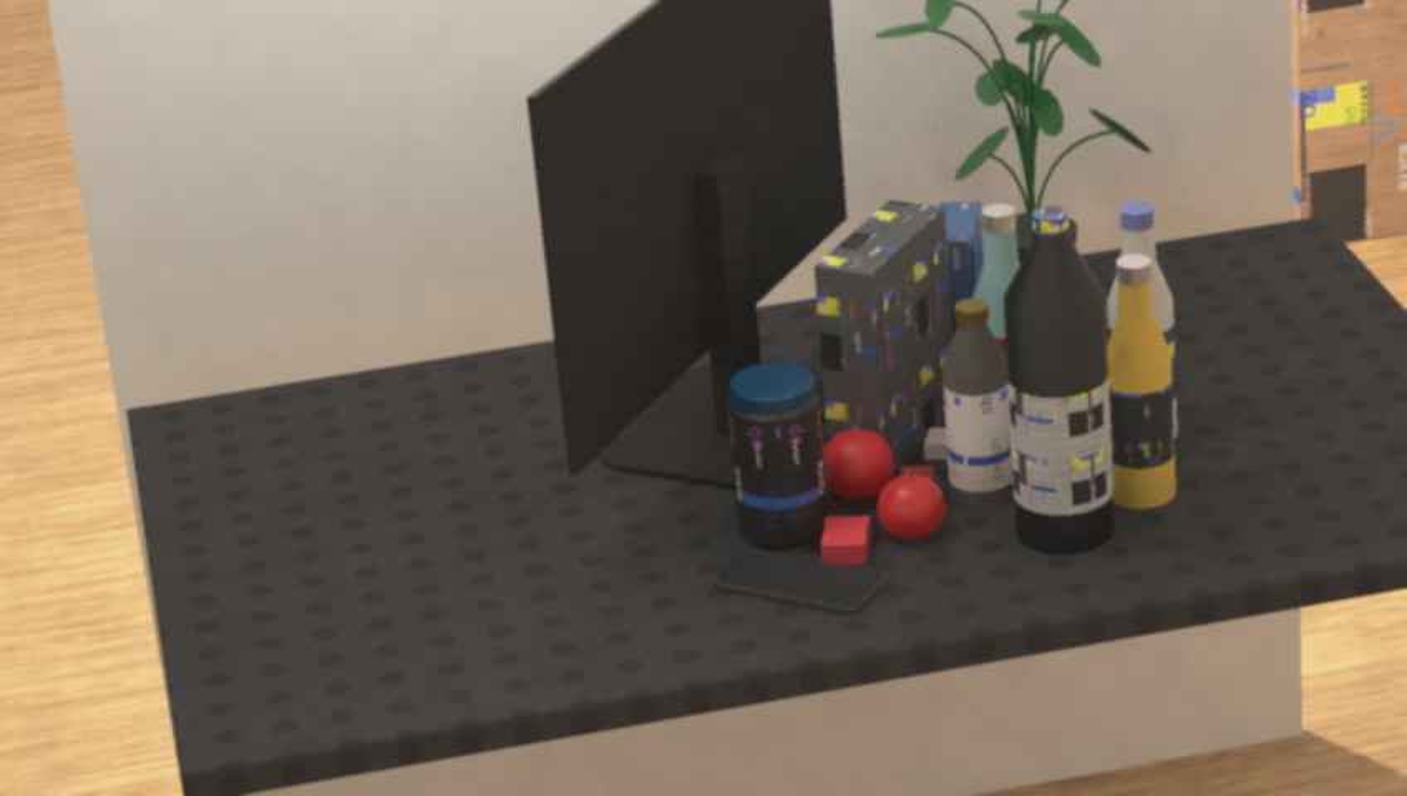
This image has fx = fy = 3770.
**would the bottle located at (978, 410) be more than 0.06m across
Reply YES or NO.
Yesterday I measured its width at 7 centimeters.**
YES

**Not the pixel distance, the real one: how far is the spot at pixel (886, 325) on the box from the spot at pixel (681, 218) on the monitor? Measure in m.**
I get 0.26m.

